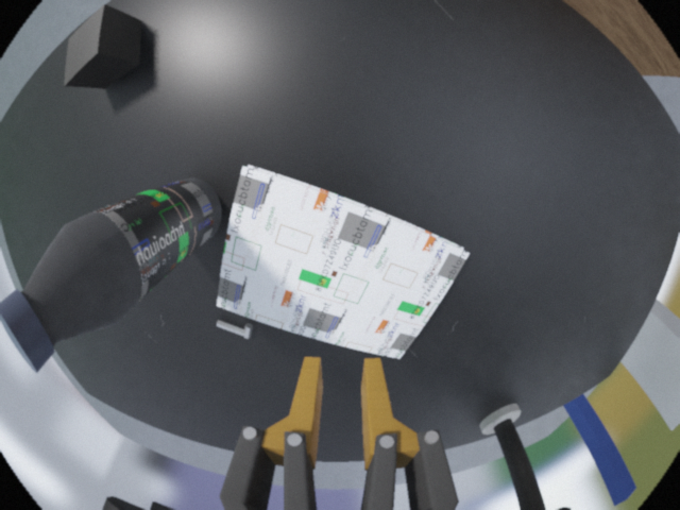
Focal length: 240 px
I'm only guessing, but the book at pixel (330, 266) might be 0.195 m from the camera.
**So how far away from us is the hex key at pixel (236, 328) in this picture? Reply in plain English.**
0.218 m.

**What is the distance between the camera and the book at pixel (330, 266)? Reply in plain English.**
The depth is 0.182 m.

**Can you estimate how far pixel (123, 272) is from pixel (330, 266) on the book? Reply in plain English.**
Around 0.137 m, point to point.

